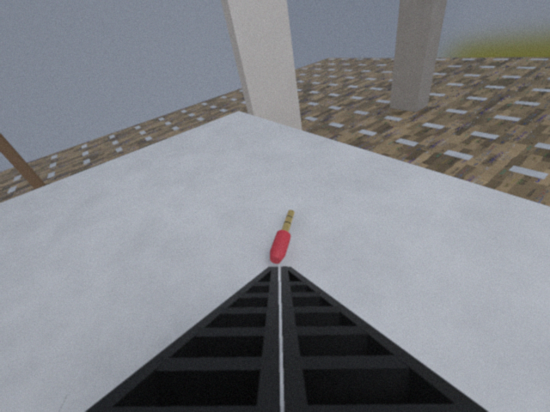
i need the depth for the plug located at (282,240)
Roughly 192 mm

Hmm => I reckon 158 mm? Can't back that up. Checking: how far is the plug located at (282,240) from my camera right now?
Roughly 192 mm

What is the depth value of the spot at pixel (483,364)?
Roughly 120 mm

